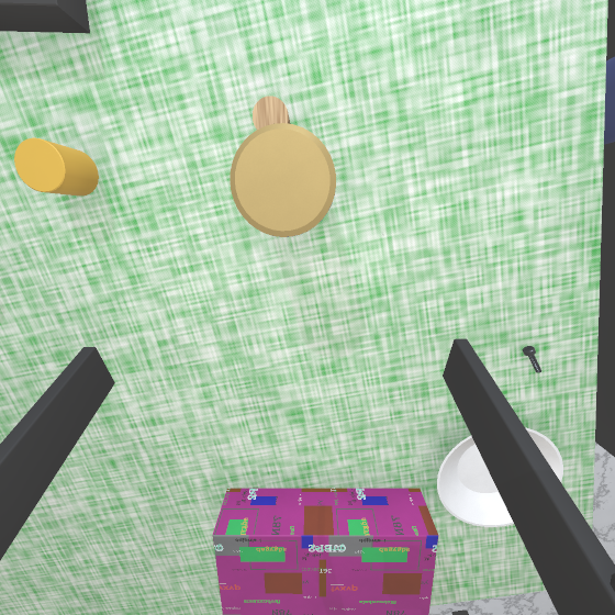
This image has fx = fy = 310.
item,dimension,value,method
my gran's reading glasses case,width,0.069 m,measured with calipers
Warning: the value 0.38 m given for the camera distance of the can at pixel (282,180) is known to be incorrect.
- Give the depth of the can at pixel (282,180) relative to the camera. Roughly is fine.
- 0.19 m
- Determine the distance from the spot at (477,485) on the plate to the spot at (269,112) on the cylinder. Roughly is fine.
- 0.48 m
